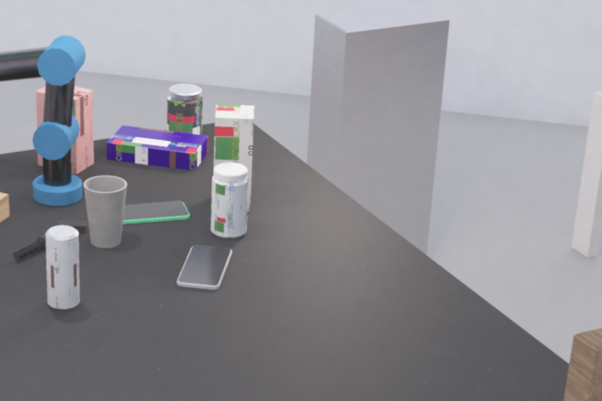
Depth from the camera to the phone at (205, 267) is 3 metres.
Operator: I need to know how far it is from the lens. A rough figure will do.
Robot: 3 metres
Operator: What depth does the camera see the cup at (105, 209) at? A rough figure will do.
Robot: 3 metres
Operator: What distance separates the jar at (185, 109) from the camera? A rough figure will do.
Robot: 3.6 metres
